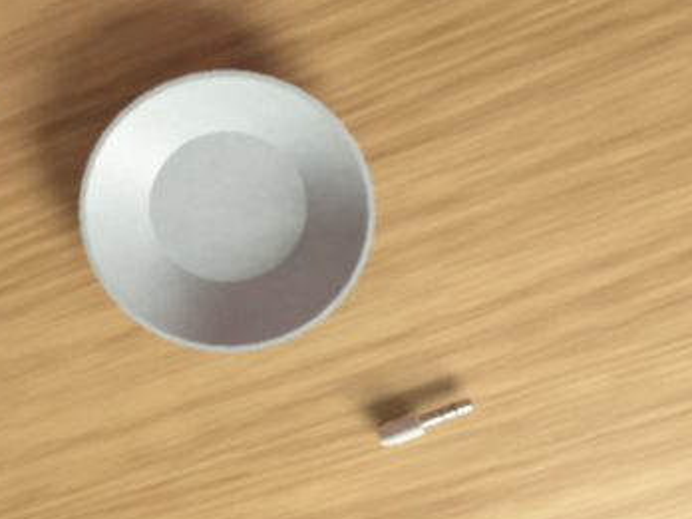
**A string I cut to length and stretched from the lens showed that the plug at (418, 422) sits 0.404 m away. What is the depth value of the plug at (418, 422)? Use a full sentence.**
The distance between the lens and the plug at (418, 422) is 0.404 m.

